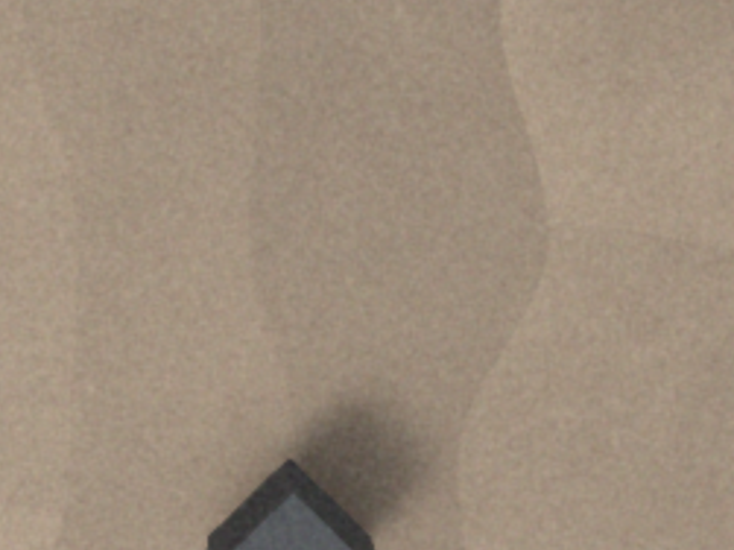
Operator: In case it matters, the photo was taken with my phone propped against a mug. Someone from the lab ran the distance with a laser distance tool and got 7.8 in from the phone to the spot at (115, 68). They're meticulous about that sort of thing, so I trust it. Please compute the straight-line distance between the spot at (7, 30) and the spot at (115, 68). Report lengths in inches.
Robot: 0.9 in.
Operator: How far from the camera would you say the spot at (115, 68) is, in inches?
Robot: 7.8 in.
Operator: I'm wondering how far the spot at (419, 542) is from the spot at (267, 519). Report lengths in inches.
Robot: 1.5 in.
